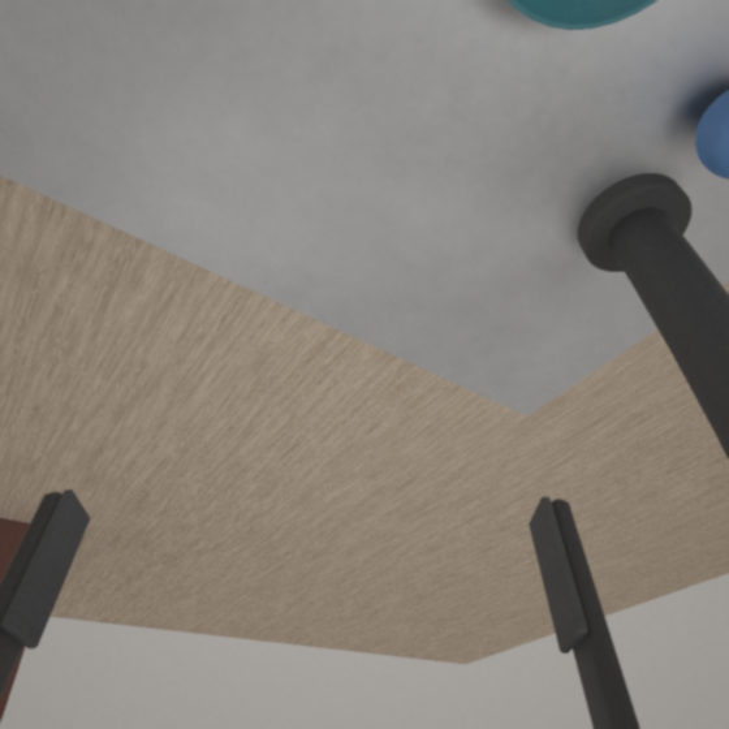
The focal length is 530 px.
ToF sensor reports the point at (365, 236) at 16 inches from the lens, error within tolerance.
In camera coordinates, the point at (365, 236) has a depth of 16 inches.
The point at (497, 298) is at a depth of 18 inches.
